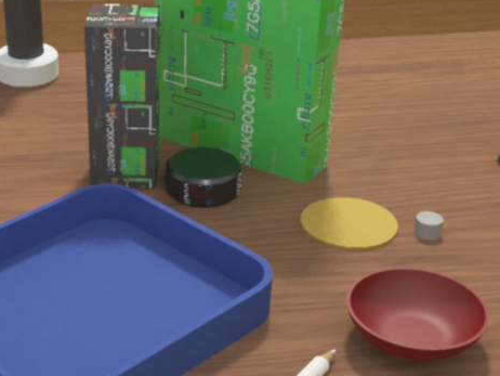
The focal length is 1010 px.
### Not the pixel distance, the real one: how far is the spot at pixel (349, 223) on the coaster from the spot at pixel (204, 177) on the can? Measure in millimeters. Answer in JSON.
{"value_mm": 161}

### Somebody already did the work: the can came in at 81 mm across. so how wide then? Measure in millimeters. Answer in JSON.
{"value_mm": 81}

